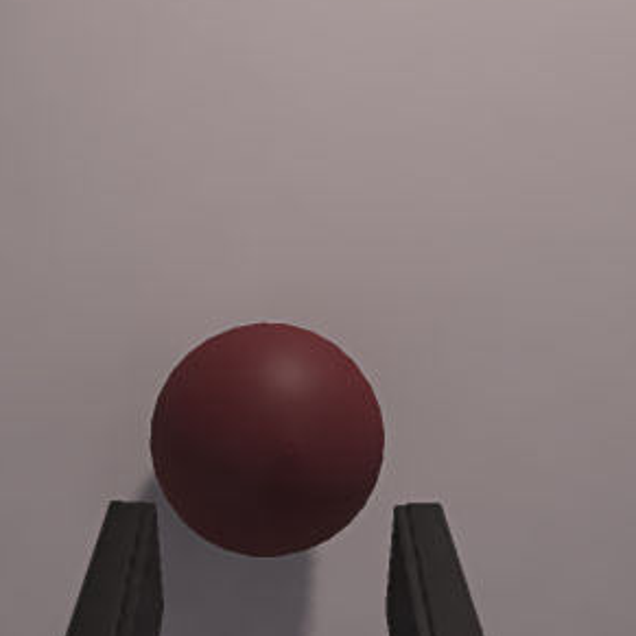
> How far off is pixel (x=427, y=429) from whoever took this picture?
It's about 10.6 inches away.
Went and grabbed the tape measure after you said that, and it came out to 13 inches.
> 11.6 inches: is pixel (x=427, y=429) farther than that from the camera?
Yes.
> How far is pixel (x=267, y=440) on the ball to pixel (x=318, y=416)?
0.6 inches
